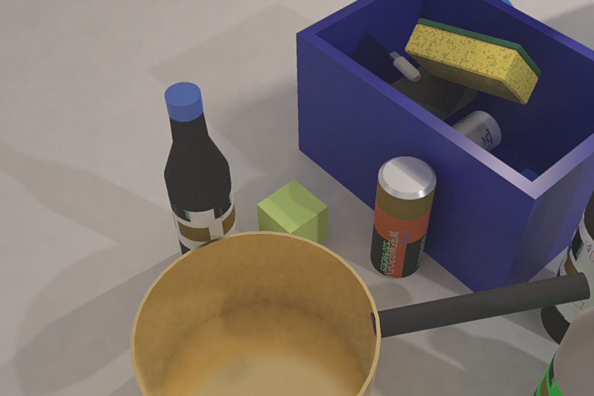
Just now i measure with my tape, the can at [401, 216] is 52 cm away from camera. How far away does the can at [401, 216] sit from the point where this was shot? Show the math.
Depth = 52.0 cm (given)
There's nothing to calculate: the depth is 52.0 cm.
